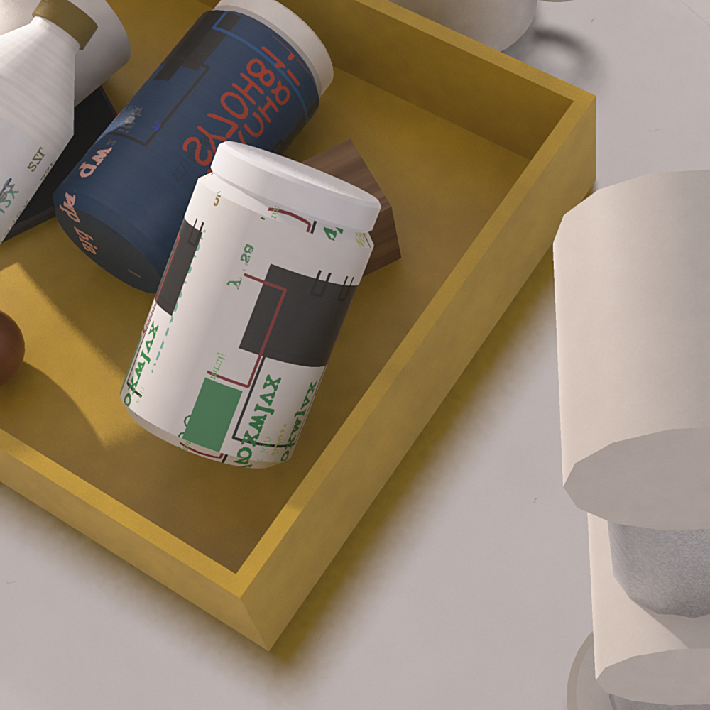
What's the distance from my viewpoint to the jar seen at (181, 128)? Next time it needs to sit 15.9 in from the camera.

33.4 in.

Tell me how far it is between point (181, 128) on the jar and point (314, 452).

6.8 in.

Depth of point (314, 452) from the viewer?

33.2 in.

